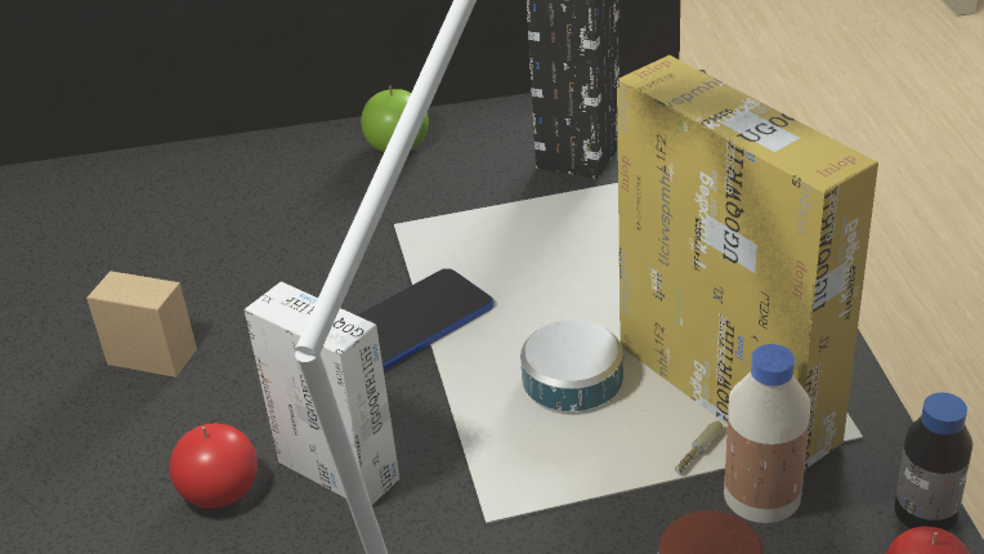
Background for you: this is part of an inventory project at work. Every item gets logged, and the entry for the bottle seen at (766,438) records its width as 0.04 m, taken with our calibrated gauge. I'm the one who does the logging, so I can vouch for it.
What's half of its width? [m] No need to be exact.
0.02 m
